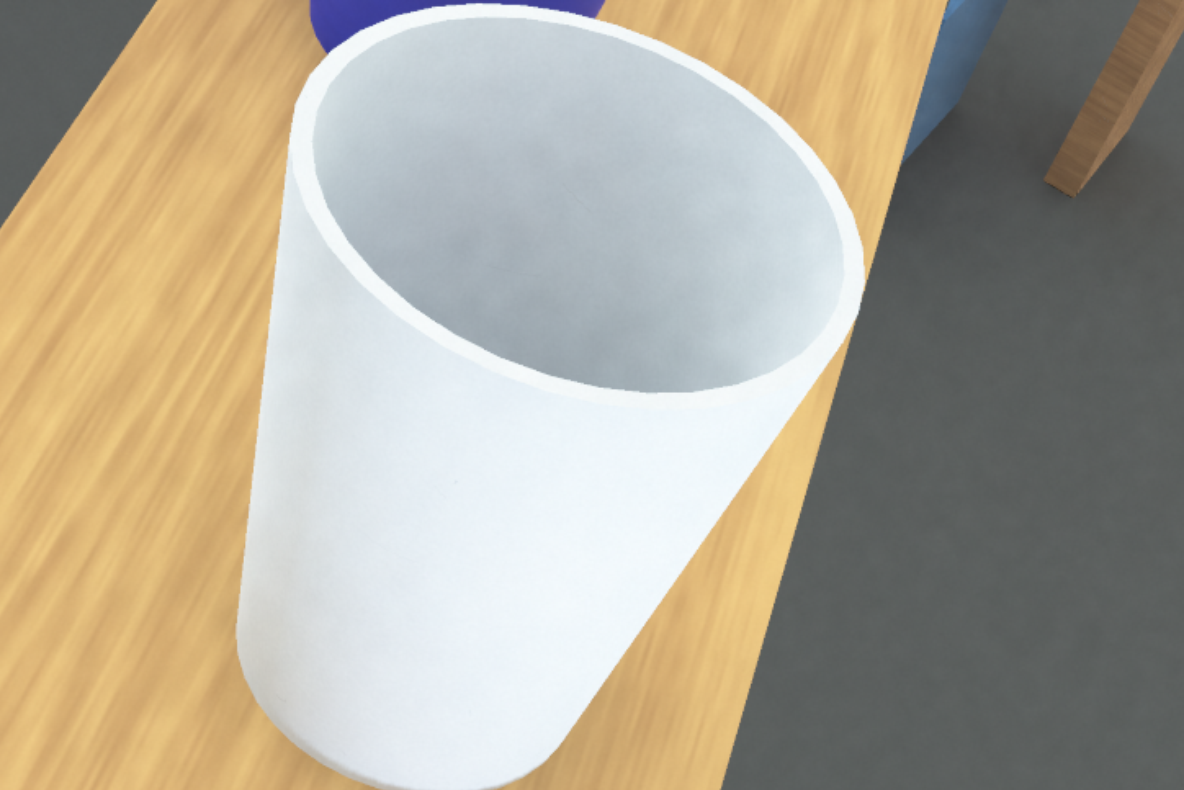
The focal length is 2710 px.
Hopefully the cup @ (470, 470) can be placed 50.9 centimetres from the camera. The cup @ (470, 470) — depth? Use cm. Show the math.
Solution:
True size ≈ 7.4 cm
Opposite edges: (263, 378), (777, 434)
Apparent size = √((777 − 263)² + (434 − 378)²) = 517 px
Distance from the camera = focal length × true size ÷ apparent size = 2710 × 7.4 ÷ 517 = 38.8 cm
